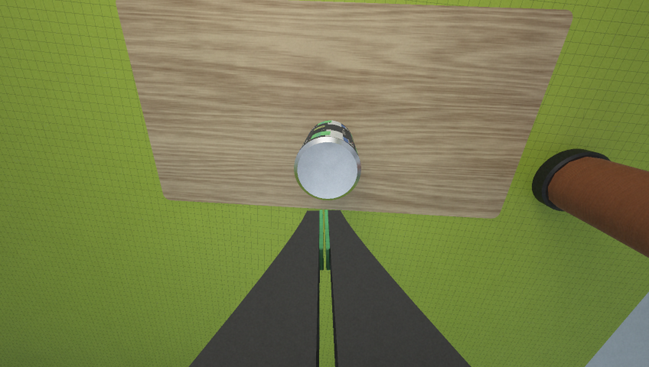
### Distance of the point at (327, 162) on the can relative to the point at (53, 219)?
527 millimetres

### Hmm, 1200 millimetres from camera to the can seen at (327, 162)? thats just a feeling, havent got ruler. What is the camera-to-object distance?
222 millimetres

